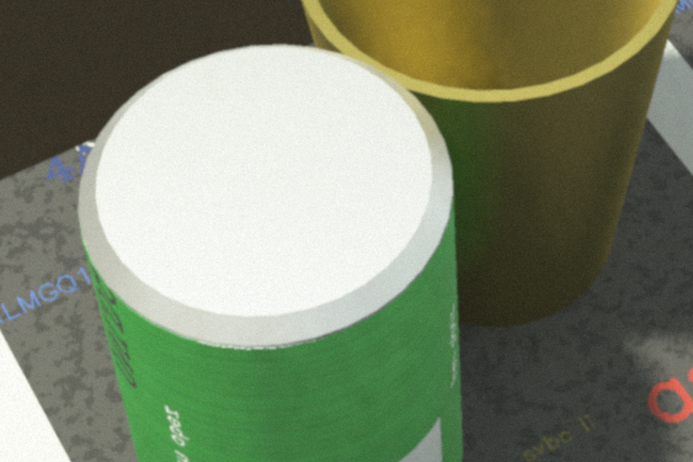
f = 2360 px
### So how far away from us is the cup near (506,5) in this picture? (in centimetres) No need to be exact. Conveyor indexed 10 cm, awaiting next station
57 cm

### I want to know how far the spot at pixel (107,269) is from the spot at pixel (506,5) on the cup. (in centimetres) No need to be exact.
15 cm

